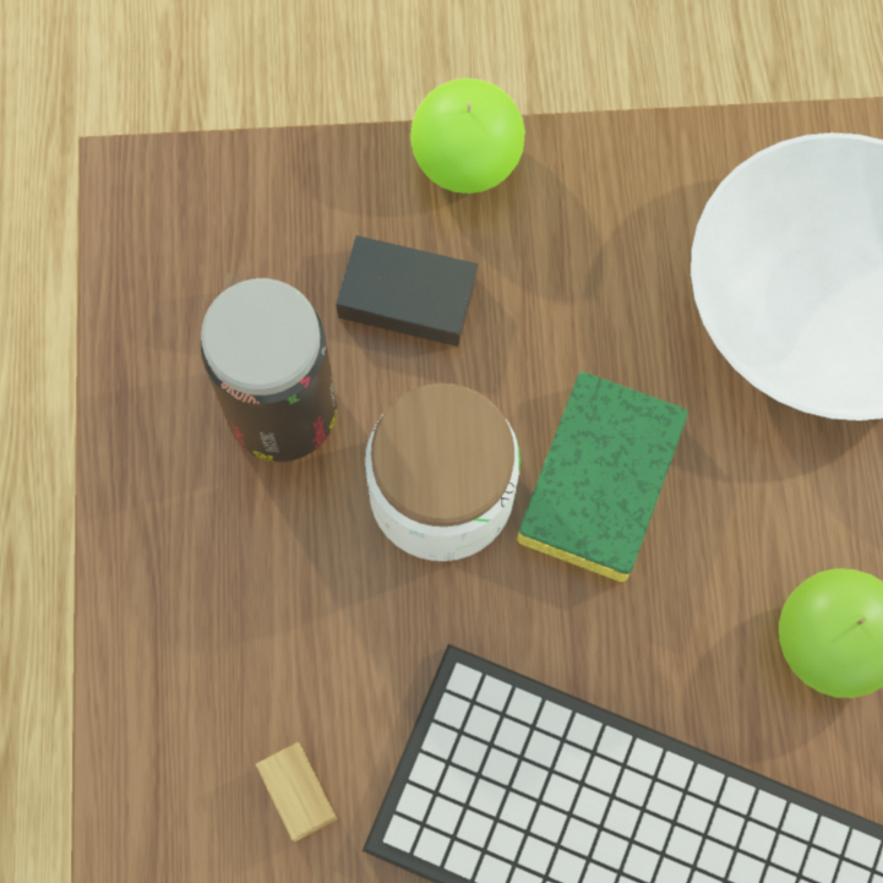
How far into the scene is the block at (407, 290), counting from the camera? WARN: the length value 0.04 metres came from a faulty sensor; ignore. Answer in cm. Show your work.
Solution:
Physical size ~ 8.1 cm
Endpoints: (344, 275), (469, 305)
Apparent size = sqrt((469 - 344)**2 + (305 - 275)**2) = 129 px
Focal length ~ 1640 px
Depth = focal length * physical size / apparent size = 1640 * 8.1 / 129 = 103.0 cm
